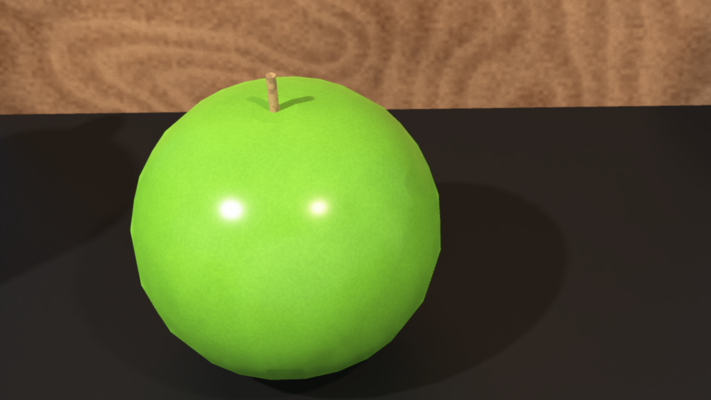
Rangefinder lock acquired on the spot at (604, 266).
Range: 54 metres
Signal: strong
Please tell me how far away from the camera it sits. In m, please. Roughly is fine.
It looks closer to 0.4 metres, so I'd double-check that 54 metres.

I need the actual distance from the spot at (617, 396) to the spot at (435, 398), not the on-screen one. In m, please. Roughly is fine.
0.05 metres

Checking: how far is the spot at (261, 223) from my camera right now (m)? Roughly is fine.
0.32 metres

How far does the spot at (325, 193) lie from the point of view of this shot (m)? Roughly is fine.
0.32 metres

